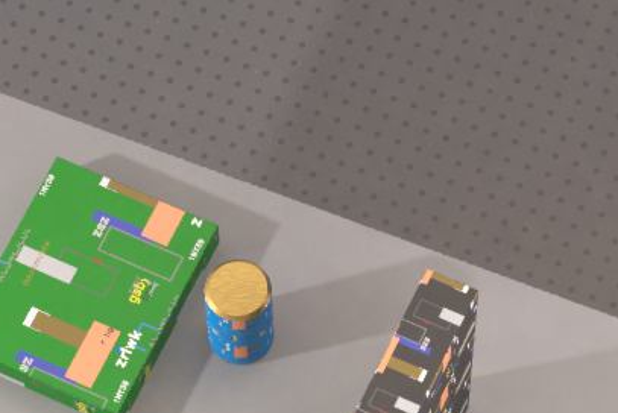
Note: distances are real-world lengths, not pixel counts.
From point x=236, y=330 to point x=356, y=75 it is 1.01 m.
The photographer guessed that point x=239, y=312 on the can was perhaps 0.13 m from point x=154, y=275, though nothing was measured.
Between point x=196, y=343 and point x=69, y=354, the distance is 0.14 m.
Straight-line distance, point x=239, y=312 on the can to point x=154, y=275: 0.14 m.
